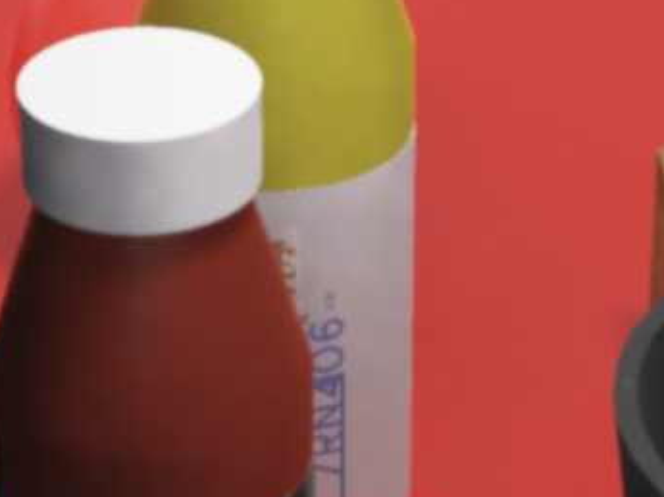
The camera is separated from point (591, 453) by 578 mm.
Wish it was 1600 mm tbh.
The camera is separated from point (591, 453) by 578 mm.
